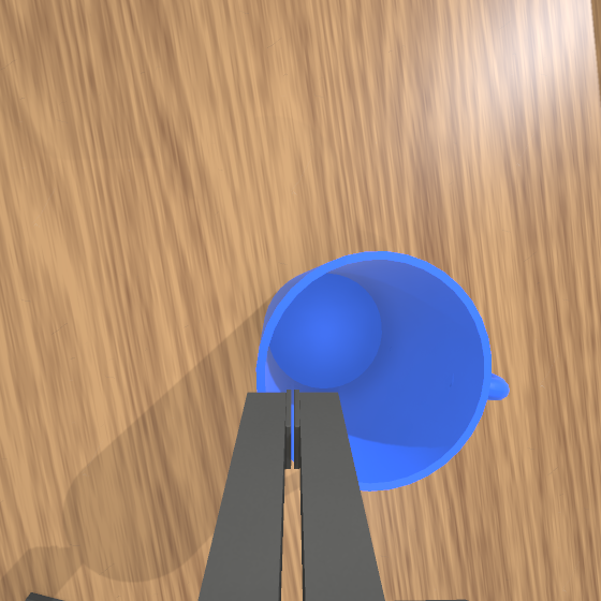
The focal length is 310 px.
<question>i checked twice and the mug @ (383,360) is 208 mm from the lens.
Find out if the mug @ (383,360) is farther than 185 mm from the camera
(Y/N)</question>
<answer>Y.</answer>
